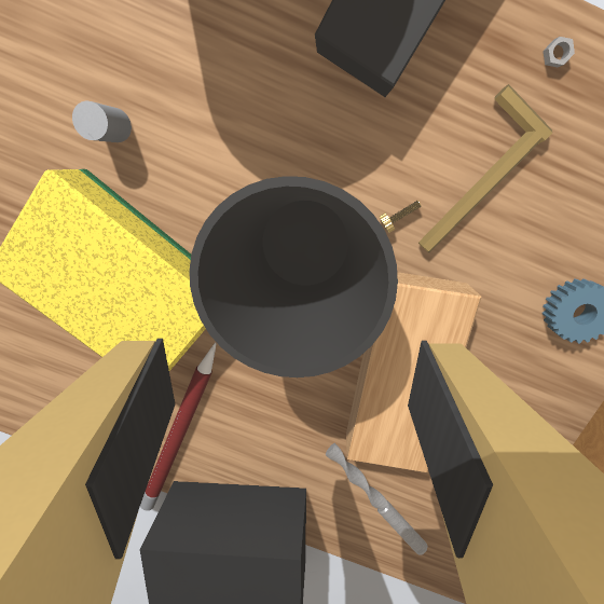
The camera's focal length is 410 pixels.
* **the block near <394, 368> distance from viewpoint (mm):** 202
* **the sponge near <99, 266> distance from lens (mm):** 189
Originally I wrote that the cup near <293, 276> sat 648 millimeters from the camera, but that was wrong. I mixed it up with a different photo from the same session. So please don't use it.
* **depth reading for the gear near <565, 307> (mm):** 201
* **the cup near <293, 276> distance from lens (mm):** 211
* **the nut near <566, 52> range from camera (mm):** 173
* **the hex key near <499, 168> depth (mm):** 185
